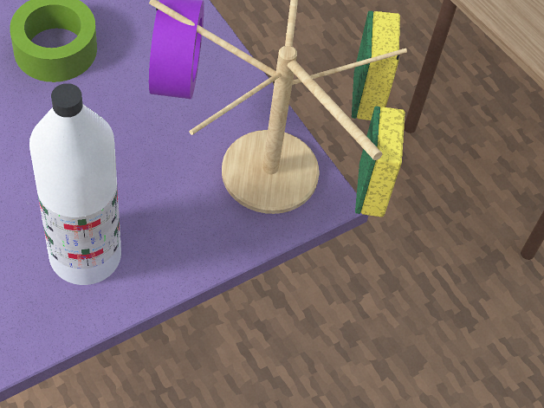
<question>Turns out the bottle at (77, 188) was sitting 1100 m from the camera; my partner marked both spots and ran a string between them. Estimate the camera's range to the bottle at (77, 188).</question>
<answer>Roughly 1118 millimeters. The 1100 m figure must have the wrong number or unit.</answer>
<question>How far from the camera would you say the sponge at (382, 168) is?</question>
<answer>Approximately 1135 millimeters.</answer>
